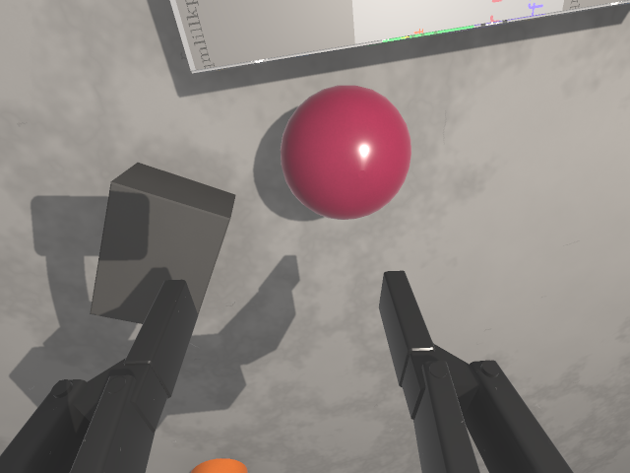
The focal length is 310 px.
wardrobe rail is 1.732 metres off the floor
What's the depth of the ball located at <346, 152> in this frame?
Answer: 0.132 metres
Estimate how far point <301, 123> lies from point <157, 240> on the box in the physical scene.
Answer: 0.097 metres
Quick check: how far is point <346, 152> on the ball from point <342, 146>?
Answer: 0.003 metres
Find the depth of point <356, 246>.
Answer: 0.231 metres
